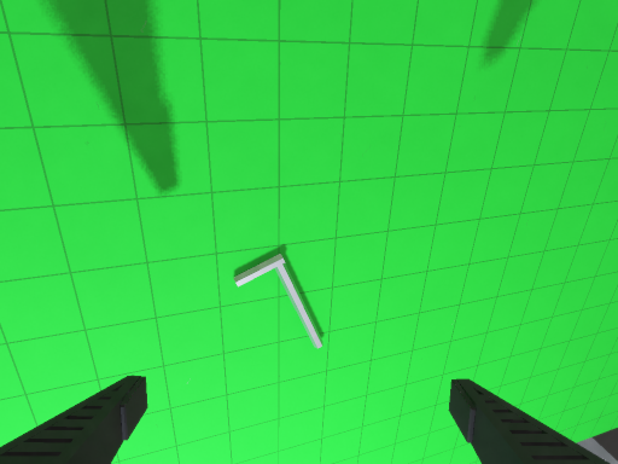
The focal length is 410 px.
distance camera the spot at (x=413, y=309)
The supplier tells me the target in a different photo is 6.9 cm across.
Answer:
25.7 cm.
